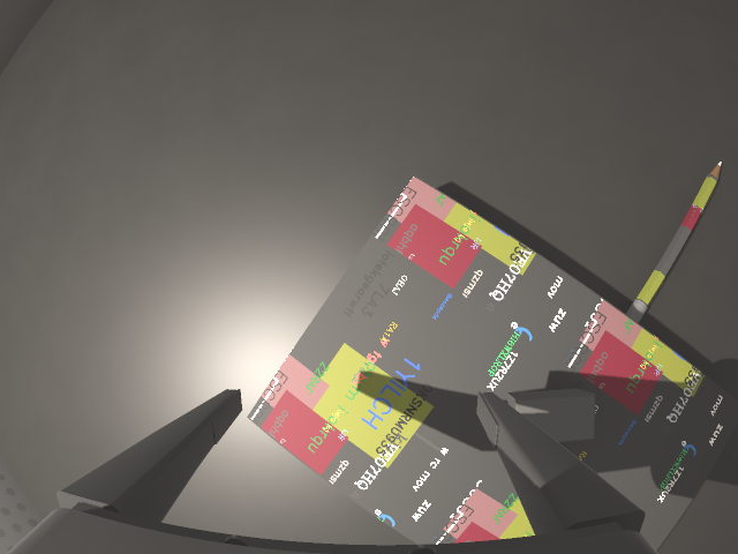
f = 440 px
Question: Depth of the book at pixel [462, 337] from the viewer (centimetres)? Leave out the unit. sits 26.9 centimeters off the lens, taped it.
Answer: 26.9

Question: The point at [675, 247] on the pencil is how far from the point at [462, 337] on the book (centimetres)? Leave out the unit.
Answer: 18.8

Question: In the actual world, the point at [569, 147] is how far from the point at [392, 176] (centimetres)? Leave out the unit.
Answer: 14.8

